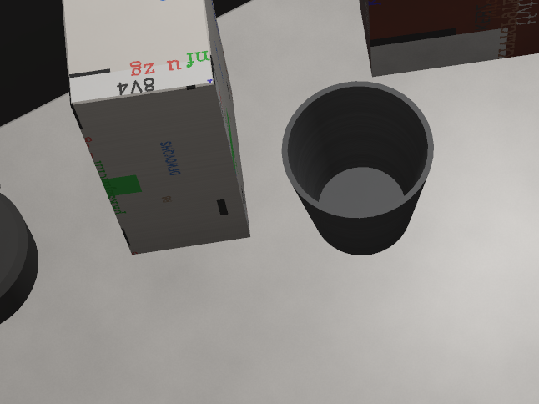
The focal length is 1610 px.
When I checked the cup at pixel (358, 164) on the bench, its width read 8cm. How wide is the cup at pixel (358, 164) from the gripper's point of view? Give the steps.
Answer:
Physical size ≈ 8.0 cm (from the question)
No estimate is needed, so the answer is 8.0 cm.
